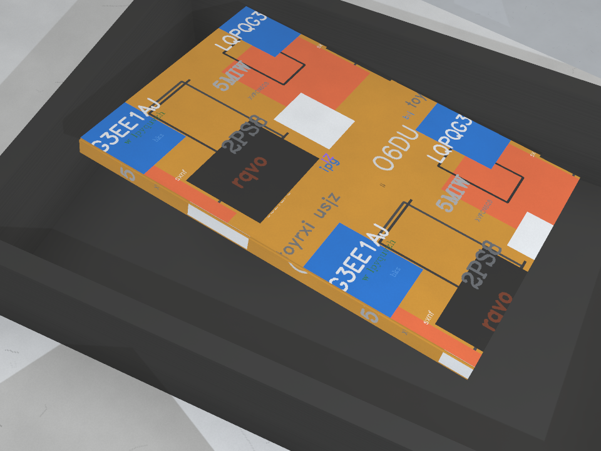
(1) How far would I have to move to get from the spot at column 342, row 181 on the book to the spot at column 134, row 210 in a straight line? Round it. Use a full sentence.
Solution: In the real scene, the spot at column 342, row 181 on the book and the spot at column 134, row 210 are separated by 15 centimeters, point to point.
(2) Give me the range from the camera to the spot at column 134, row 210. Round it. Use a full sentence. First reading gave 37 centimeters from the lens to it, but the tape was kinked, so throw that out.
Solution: Along the camera's viewing axis, the spot at column 134, row 210 is 55 centimeters out.
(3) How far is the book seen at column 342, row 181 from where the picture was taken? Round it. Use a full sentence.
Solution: Along the camera's viewing axis, the book seen at column 342, row 181 is 47 centimeters out.
